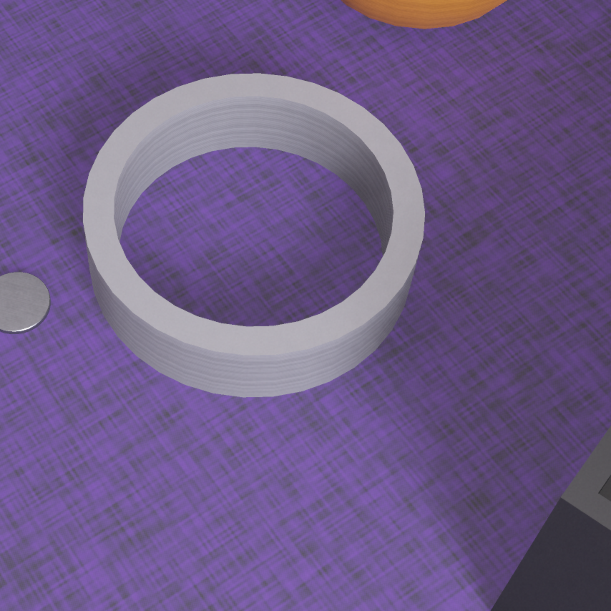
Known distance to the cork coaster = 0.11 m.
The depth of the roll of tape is 0.39 m.
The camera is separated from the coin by 0.37 m.
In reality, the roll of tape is 0.09 m wide.
